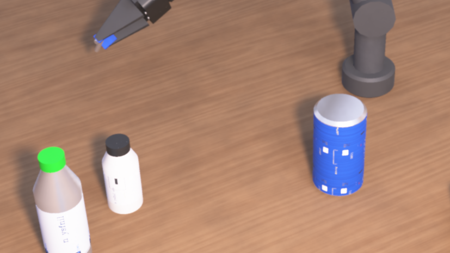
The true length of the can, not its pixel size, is 133 millimeters.
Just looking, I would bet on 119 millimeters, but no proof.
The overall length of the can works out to 133 millimeters.
